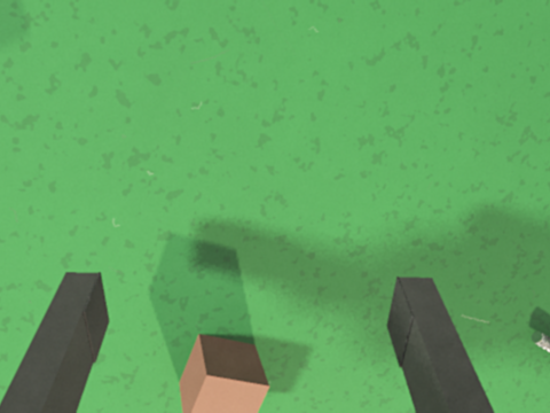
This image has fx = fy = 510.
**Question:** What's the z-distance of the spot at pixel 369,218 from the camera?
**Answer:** about 20 cm

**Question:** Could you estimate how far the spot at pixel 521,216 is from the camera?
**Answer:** about 21.8 cm

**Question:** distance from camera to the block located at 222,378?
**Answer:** about 18.1 cm

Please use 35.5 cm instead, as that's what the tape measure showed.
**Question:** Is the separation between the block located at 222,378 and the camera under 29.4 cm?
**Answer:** no

